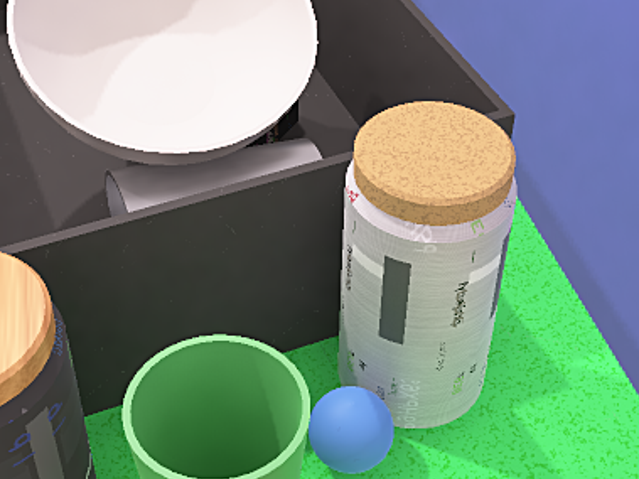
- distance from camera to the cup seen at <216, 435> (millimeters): 482
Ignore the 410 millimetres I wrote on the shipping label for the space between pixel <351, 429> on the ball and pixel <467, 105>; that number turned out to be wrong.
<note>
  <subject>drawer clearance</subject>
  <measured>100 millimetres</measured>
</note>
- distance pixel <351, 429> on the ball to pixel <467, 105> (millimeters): 175
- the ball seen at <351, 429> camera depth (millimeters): 513
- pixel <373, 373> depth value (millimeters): 533
